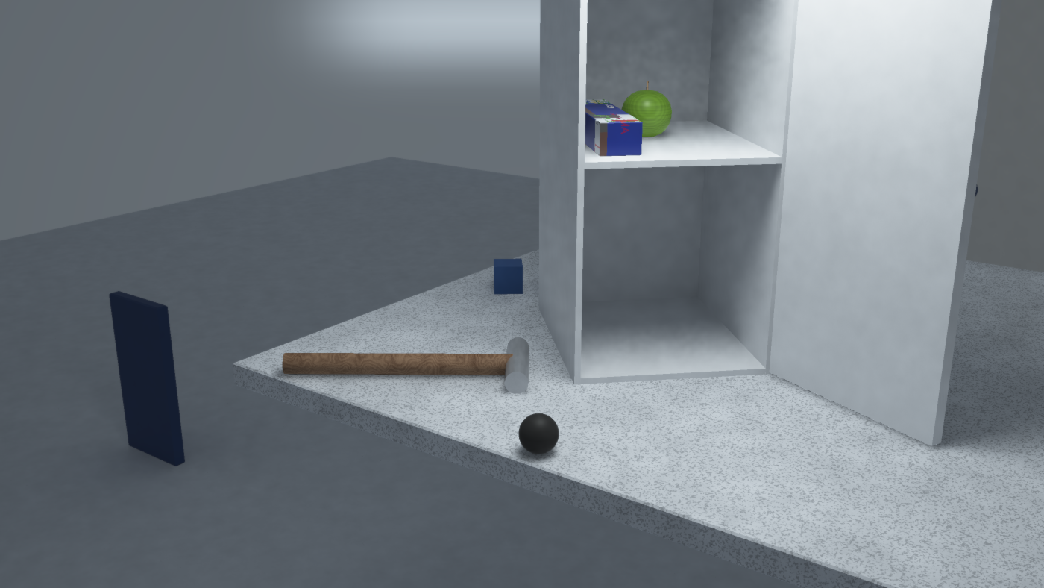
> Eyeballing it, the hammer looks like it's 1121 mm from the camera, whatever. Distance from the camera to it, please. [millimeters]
1191 mm
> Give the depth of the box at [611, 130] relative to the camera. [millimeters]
1125 mm
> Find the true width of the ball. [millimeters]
39 mm
